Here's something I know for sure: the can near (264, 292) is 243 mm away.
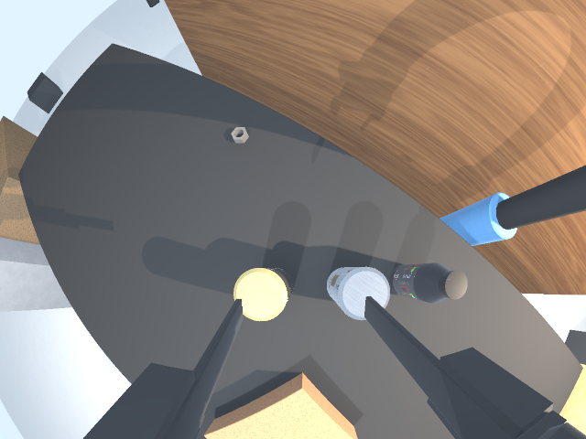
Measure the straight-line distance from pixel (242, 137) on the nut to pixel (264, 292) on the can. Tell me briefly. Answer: Straight line: 301 mm.
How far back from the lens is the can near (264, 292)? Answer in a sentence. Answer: It's 243 mm away.
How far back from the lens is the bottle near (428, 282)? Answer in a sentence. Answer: That's 252 mm.
